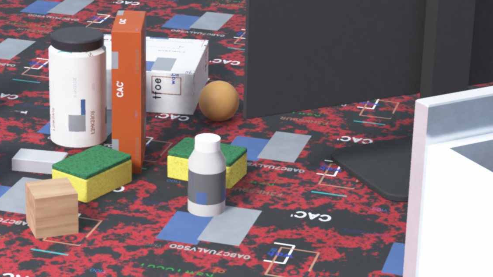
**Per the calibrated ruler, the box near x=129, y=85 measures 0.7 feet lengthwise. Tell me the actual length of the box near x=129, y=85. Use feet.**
0.7 feet.

